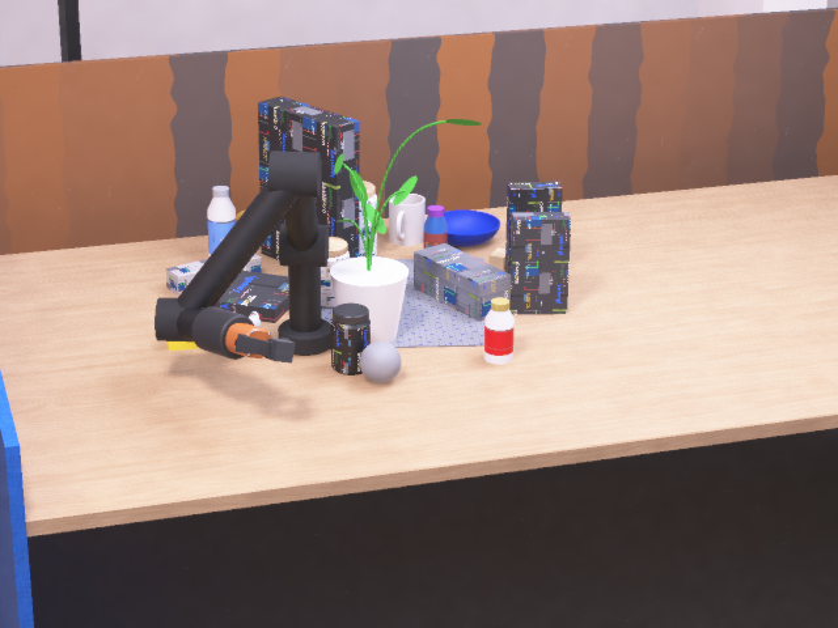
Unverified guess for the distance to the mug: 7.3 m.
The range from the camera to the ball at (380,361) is 3.1 m.
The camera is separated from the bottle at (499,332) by 3.19 m.
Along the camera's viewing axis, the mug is 3.67 m out.
